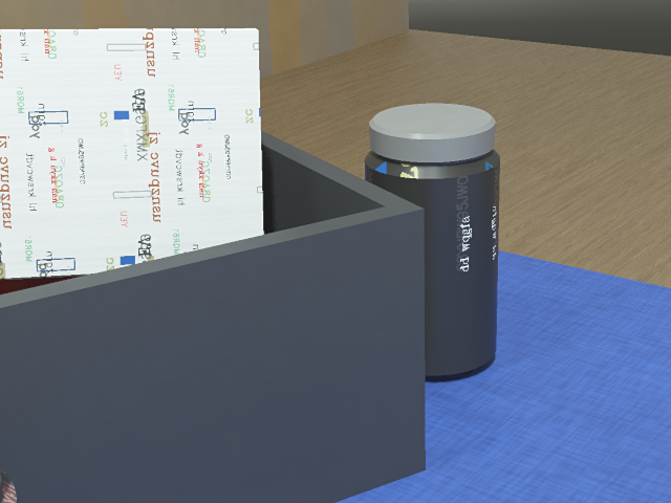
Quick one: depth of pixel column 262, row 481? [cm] 45.6
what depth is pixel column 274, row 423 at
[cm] 45.1
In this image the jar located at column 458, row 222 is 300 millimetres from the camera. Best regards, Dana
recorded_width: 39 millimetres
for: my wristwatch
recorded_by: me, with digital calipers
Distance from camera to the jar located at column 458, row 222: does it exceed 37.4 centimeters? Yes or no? no
